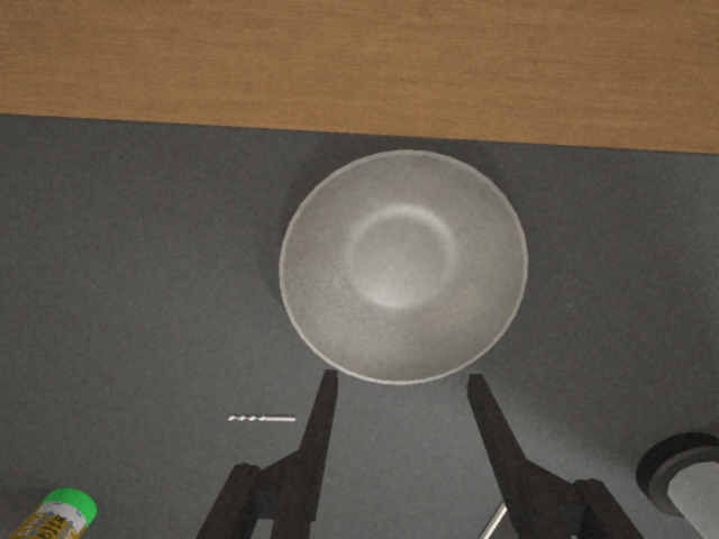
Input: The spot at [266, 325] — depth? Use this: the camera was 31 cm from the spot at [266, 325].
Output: 31 cm
